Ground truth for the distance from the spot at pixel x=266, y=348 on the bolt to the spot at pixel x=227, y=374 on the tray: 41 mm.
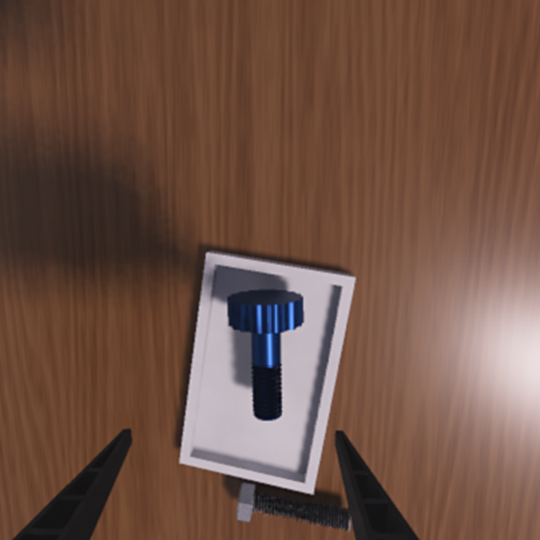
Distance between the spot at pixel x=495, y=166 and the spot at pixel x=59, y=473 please 281 mm
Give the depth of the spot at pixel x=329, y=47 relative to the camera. 177 mm
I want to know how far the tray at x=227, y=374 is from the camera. 202 mm
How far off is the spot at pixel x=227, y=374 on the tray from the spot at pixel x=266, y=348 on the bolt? 41 mm
